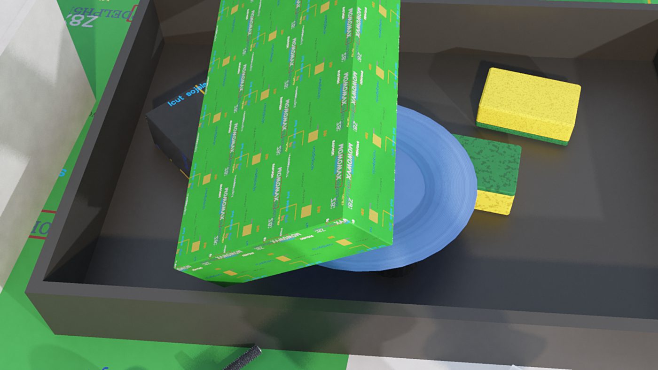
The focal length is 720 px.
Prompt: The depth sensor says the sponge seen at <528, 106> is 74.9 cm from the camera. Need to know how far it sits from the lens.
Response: That's given as 74.9 cm.

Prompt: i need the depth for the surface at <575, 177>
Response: That's 72.9 cm.

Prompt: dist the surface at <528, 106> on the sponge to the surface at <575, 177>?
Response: I get 8.8 cm.

